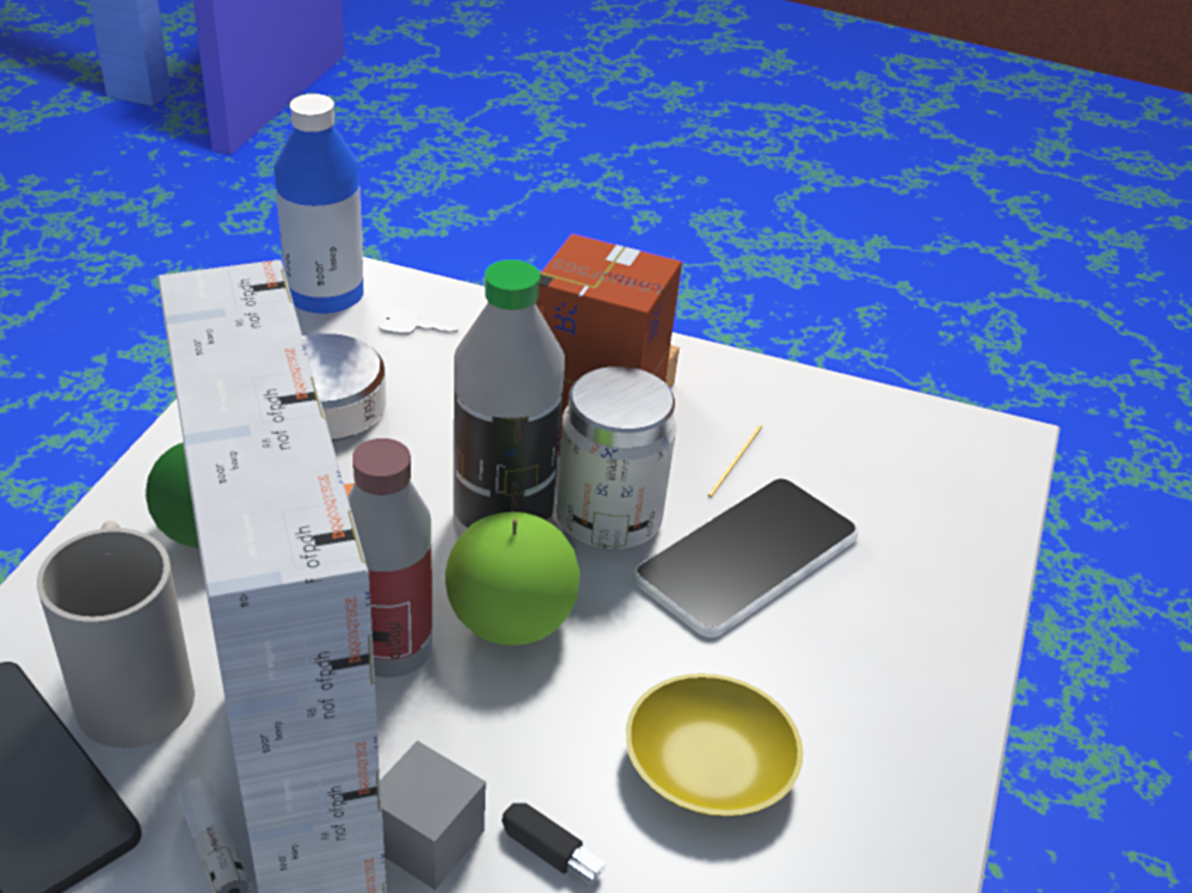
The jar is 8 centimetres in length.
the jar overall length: 8 centimetres
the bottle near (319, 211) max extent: 12 centimetres
